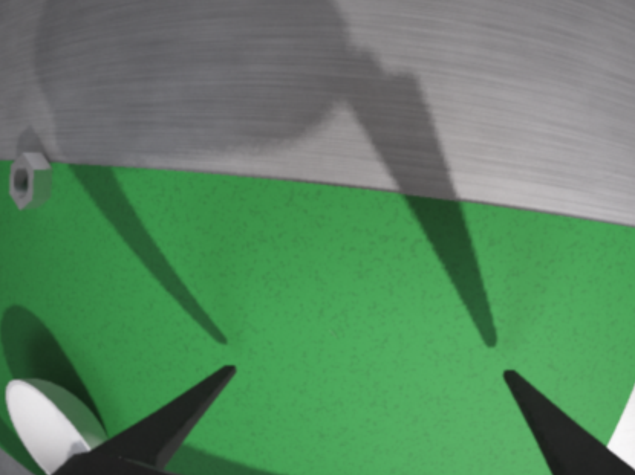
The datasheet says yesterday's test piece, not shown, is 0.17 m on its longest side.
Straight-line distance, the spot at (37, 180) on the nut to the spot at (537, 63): 0.23 m.
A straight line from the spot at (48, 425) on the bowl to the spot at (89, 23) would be 0.25 m long.
